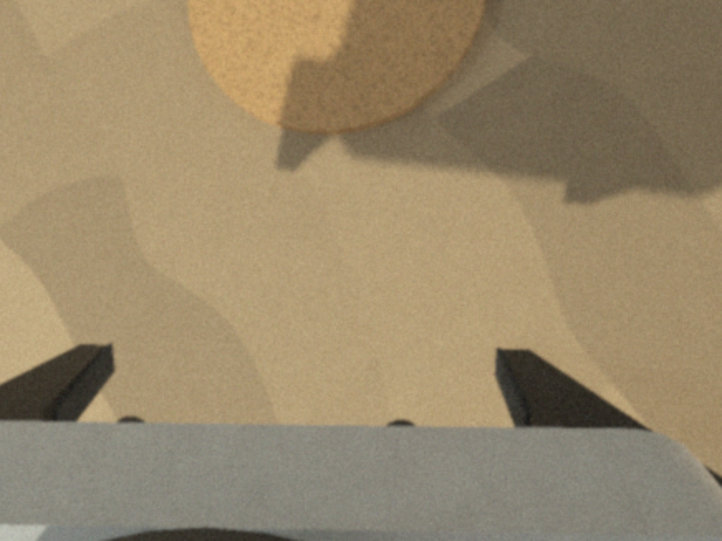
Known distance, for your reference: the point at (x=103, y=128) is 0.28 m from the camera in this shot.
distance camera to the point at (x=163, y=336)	0.265 m
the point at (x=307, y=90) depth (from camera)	0.263 m
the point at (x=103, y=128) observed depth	0.28 m
